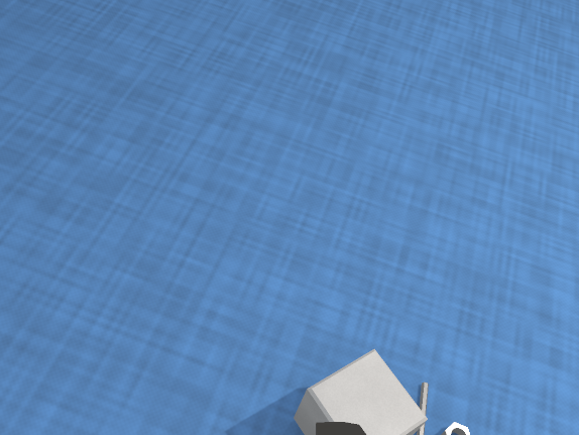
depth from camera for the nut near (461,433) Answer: 32.3 cm.
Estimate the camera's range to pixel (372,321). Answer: 36 cm.
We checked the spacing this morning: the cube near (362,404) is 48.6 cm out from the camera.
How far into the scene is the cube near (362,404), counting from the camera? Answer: 48.6 cm.
